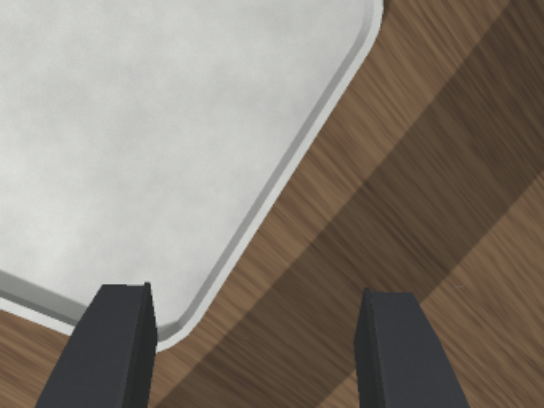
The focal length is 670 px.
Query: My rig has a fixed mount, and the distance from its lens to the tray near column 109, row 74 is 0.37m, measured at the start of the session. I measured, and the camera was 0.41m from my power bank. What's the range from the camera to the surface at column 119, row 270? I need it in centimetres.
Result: 40.9cm.
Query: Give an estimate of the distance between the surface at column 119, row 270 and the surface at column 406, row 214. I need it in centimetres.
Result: 21.2cm.
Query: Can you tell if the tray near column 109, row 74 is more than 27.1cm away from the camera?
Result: Yes.
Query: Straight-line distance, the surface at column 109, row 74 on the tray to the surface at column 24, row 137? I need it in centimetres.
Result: 5.8cm.
